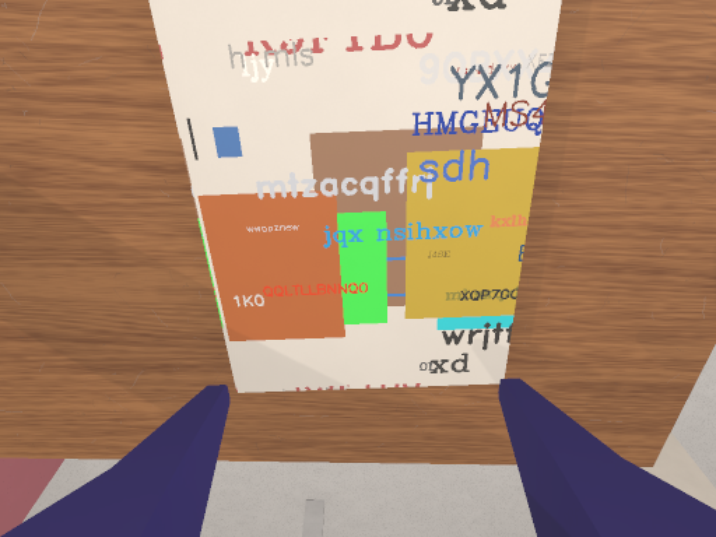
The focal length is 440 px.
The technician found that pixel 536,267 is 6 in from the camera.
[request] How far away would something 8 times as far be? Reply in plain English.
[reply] It works out to 48 in.
